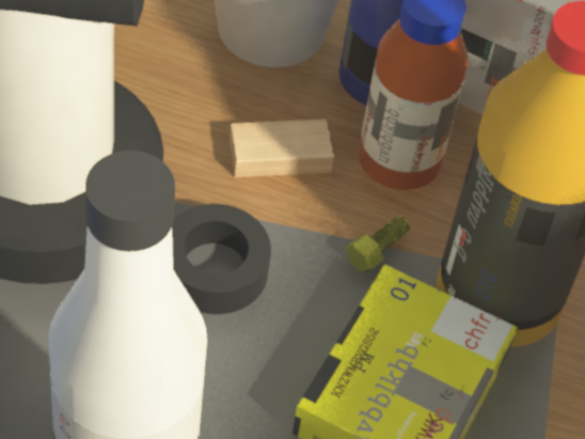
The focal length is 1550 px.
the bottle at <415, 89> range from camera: 30 inches
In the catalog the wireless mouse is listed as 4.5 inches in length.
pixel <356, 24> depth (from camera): 32.3 inches
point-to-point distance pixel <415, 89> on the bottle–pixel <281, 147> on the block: 3.5 inches
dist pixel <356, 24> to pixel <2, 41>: 8.9 inches
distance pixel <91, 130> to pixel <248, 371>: 5.4 inches
